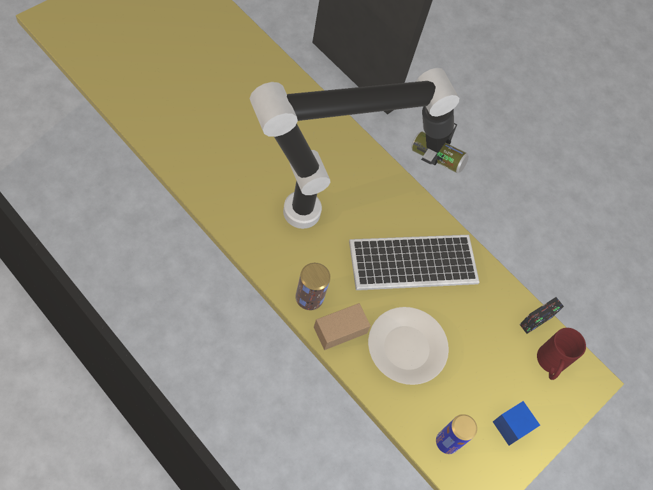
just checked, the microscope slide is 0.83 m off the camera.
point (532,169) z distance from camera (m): 2.84
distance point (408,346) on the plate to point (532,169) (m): 1.33
